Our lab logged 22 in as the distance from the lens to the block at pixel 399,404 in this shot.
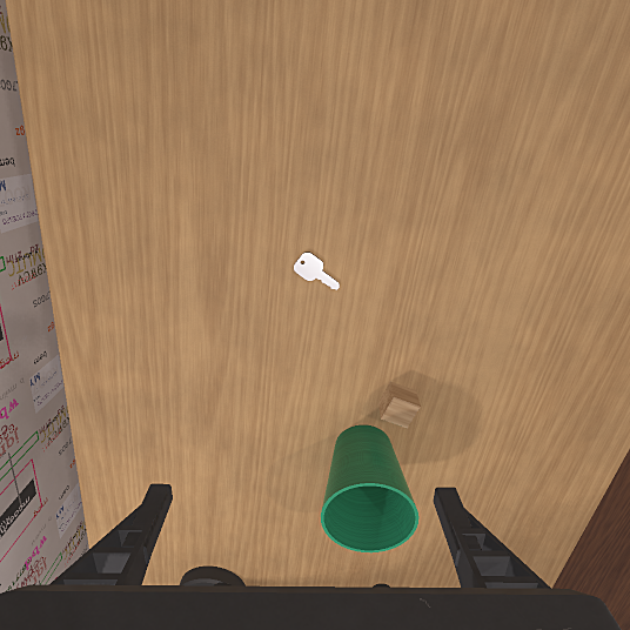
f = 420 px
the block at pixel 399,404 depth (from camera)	22 in
